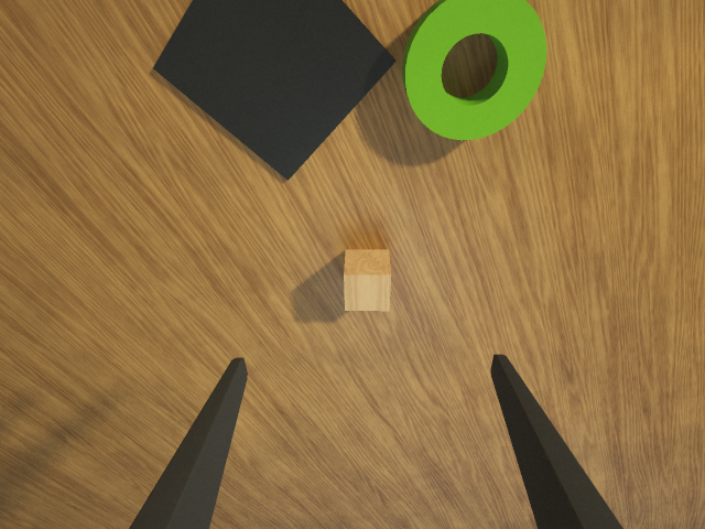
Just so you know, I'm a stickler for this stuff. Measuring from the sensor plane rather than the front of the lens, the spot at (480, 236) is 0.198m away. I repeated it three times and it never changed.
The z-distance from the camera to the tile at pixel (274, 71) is 0.155m.
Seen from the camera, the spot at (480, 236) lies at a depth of 0.198m.
